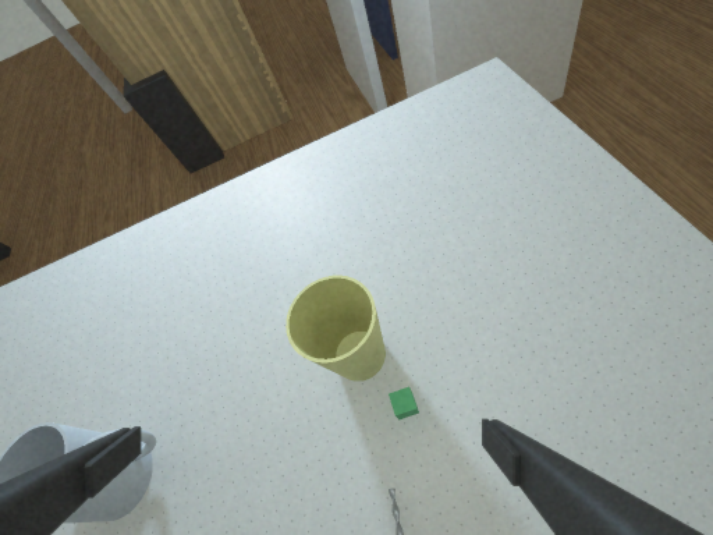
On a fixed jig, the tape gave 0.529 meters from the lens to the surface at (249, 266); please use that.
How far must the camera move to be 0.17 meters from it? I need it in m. 0.359 meters
